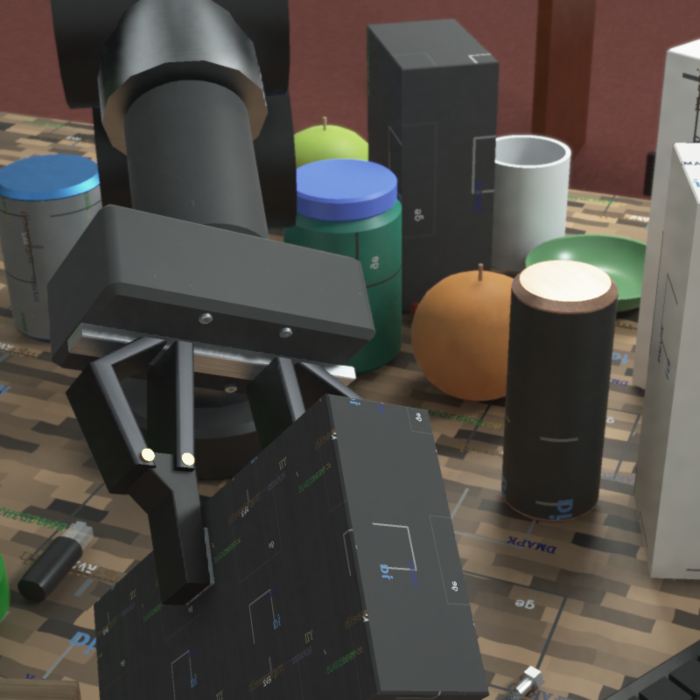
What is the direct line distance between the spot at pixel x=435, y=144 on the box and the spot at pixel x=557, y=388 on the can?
0.254 m

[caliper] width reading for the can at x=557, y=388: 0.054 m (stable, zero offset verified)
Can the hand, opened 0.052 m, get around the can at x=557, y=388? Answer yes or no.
No

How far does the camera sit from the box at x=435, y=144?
0.87 m

